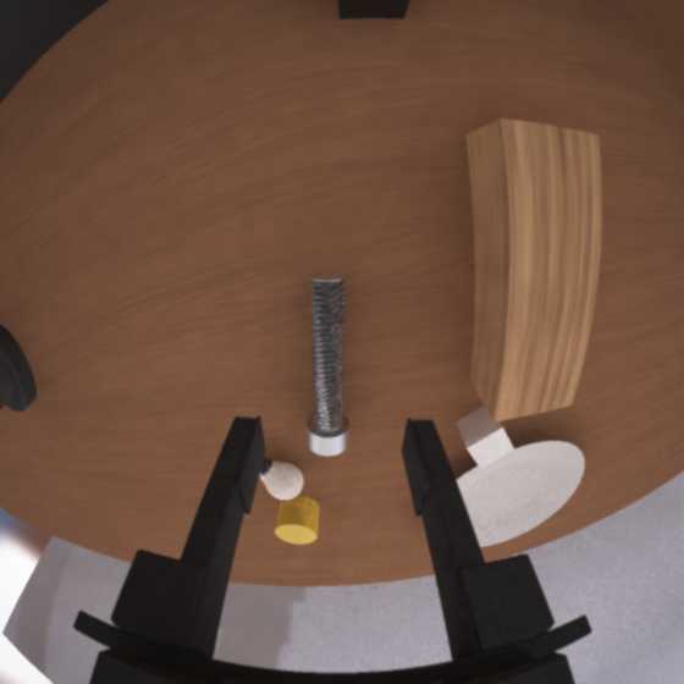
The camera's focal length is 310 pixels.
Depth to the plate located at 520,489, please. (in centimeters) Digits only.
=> 21.9
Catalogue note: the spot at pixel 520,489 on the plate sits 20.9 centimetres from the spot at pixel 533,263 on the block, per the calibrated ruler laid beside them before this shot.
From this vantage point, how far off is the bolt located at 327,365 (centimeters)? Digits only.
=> 15.2
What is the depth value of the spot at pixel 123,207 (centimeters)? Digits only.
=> 13.5
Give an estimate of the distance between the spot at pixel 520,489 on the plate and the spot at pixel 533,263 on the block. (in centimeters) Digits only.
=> 20.9
